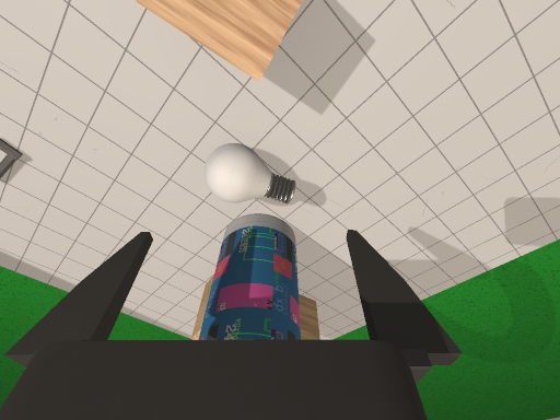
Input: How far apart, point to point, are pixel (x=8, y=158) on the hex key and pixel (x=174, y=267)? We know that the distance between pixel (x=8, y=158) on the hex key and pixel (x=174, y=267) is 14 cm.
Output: 14 cm
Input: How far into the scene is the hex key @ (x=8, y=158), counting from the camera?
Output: about 17.6 cm
